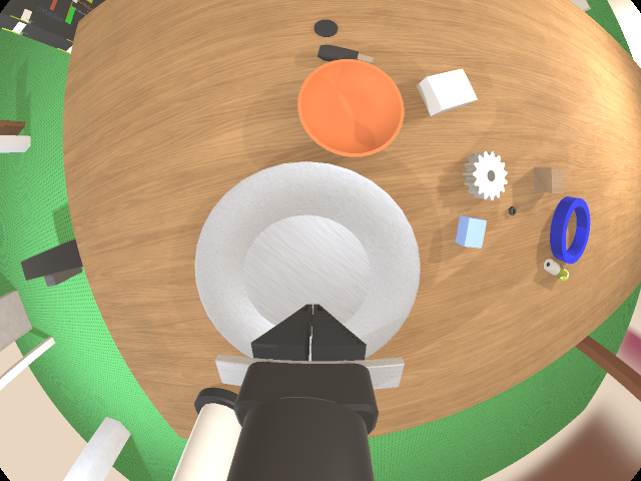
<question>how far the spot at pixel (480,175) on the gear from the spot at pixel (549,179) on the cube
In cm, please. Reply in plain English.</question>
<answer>Estimated: 11.5 cm.</answer>
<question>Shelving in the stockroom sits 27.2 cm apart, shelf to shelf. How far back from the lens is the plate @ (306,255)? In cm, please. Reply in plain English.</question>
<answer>Estimated at 23.1 cm.</answer>
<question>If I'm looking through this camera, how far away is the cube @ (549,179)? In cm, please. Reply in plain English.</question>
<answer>19.5 cm from the camera.</answer>
